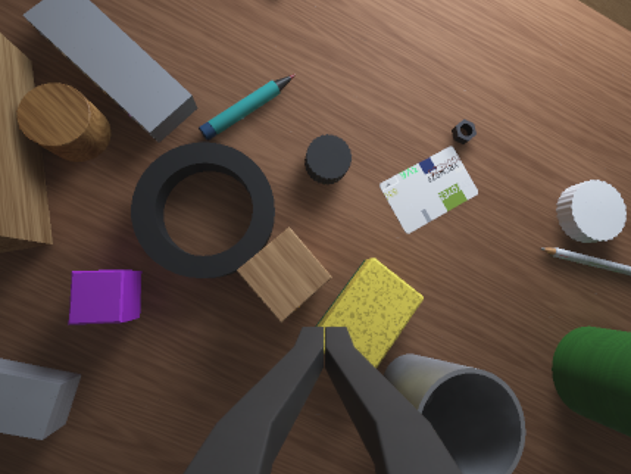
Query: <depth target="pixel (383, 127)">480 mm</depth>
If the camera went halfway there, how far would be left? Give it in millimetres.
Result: 240 mm
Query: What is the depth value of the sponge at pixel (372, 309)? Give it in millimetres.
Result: 412 mm
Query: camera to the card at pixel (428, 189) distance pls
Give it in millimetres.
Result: 476 mm
